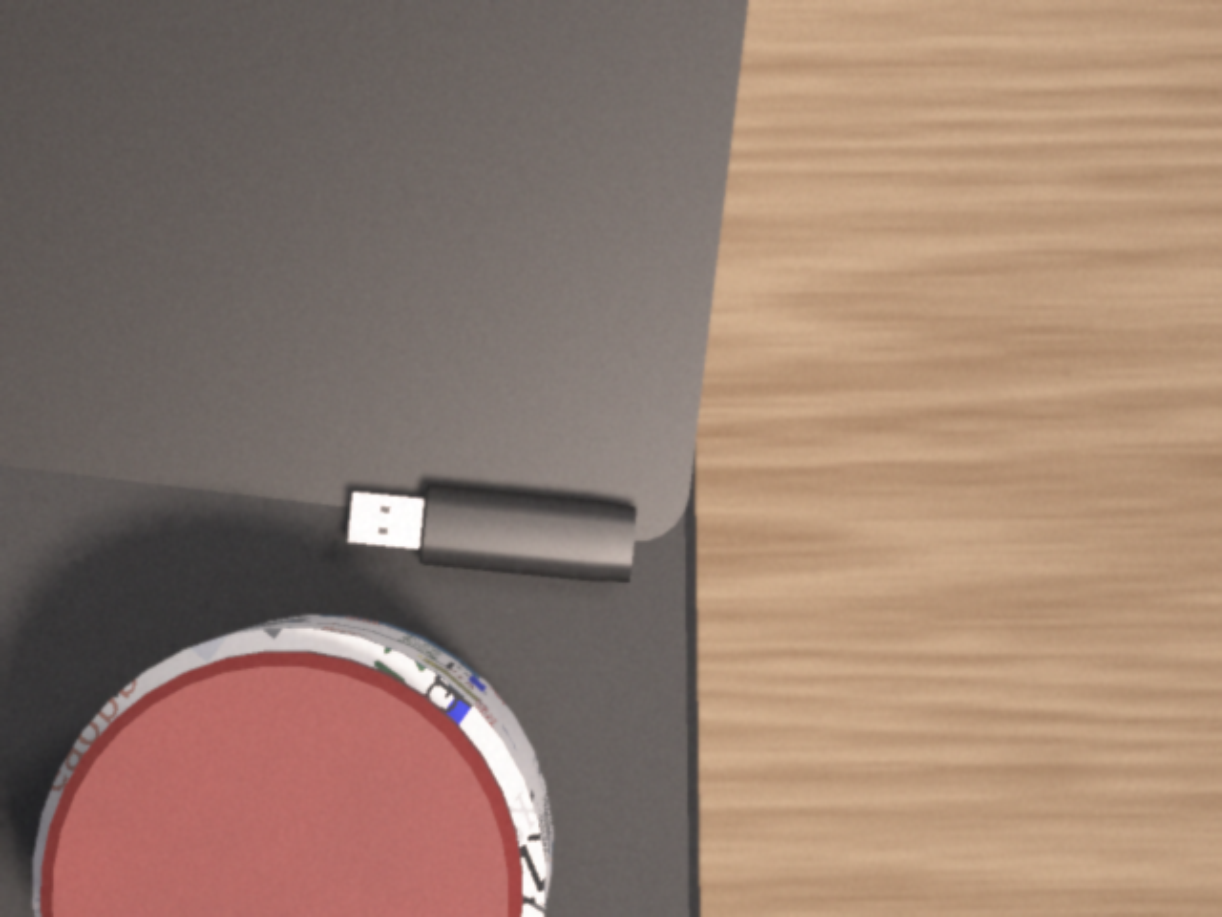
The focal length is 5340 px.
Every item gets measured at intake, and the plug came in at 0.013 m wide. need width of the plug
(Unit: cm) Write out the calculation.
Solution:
Actual span = 1.3 cm (as stated)
No estimate is needed, so the answer is 1.3 cm.
